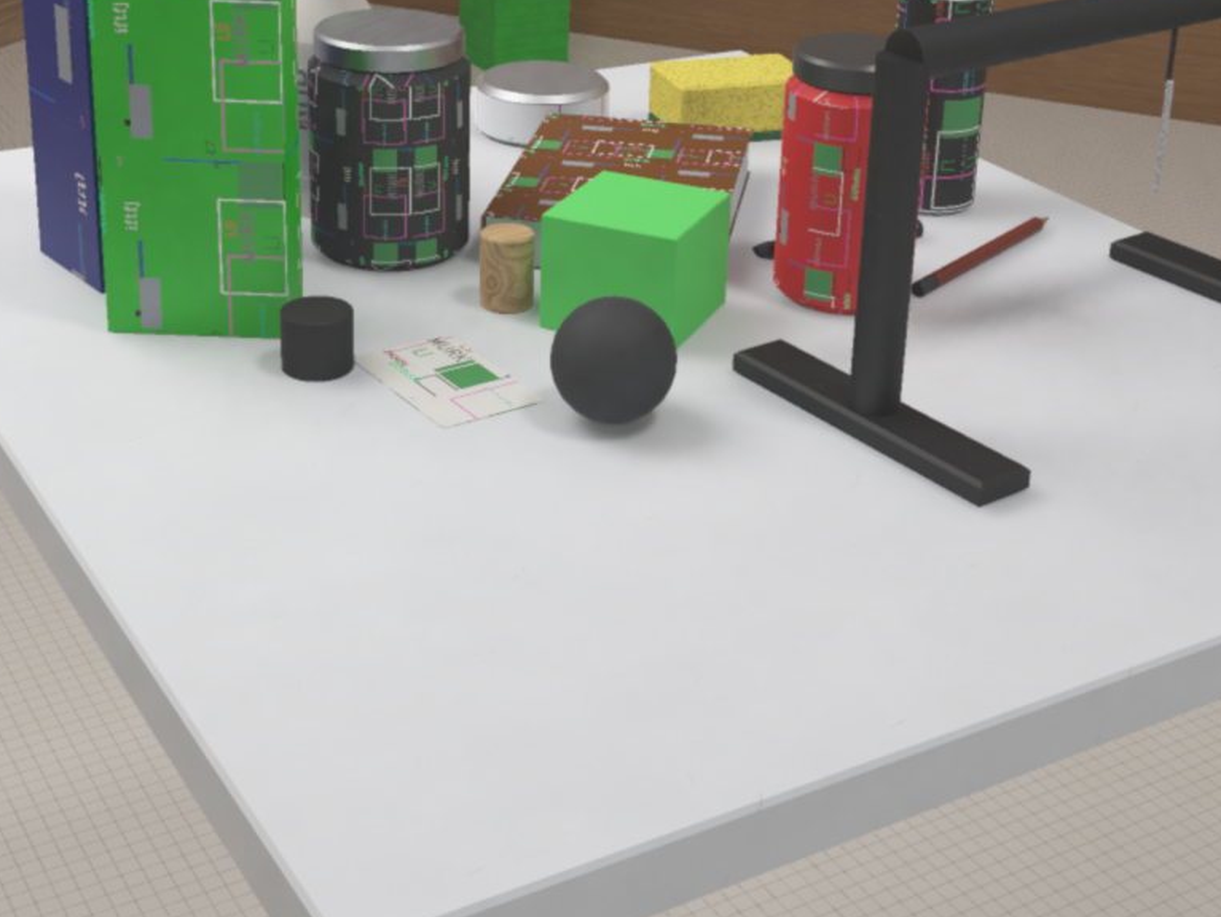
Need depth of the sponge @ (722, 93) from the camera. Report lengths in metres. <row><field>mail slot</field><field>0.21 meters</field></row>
1.265
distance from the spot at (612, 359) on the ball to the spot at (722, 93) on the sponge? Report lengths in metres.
0.422
